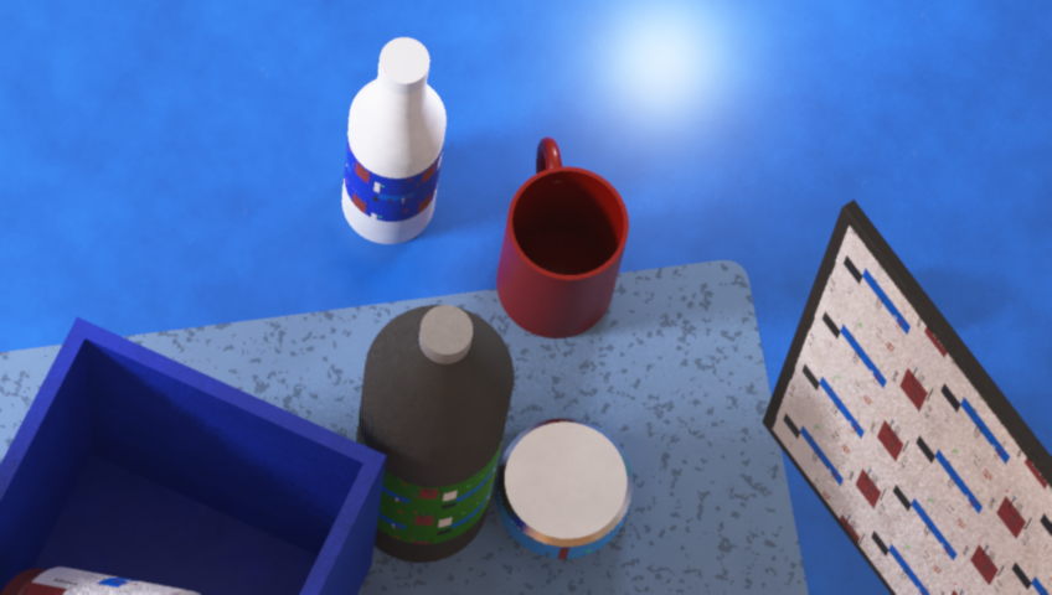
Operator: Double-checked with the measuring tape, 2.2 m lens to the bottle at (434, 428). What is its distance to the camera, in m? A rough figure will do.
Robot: 2.2 m
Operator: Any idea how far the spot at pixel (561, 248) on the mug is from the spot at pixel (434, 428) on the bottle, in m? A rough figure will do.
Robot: Approx. 0.3 m
